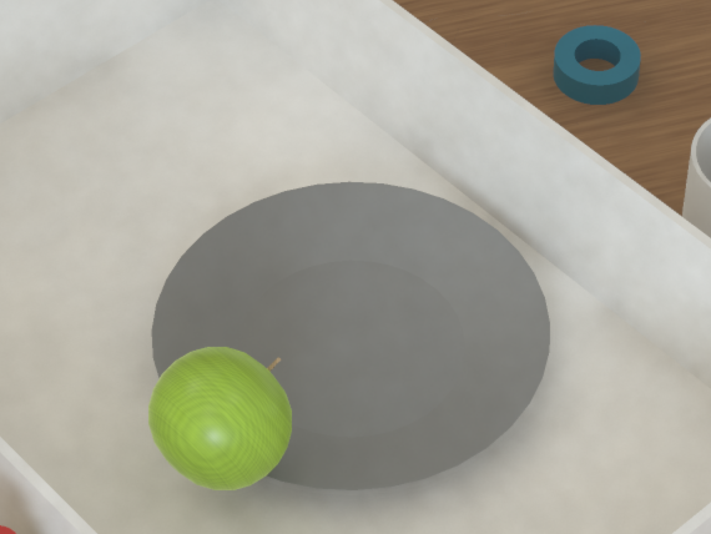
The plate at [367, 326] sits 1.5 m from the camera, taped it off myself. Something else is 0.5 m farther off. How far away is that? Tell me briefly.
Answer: That comes to 2 m.
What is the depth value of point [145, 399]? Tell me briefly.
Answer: The range from the camera to point [145, 399] is 1.47 m.
